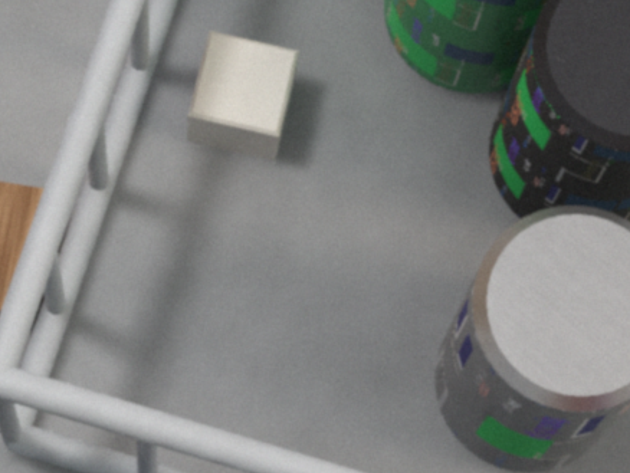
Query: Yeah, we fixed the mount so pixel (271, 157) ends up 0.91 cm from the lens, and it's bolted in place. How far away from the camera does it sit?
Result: I think there's been a mix-up: it looks like 0.907 m, not 0.91 cm.
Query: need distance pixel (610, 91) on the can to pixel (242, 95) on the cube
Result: 0.148 m.
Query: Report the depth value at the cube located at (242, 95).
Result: 0.883 m.
